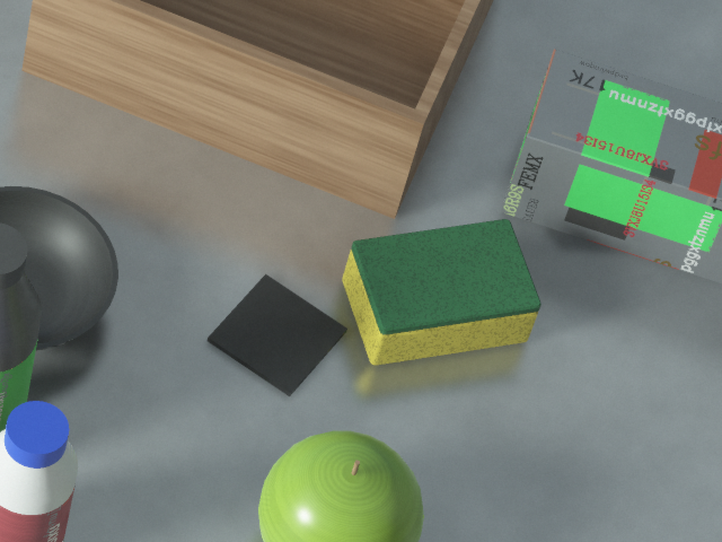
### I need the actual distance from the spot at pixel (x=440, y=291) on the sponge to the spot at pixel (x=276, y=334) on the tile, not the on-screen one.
0.09 m

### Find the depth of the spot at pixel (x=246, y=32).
2 m

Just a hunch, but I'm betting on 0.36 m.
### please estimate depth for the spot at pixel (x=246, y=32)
2 m

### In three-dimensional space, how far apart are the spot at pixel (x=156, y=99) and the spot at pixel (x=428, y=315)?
0.2 m

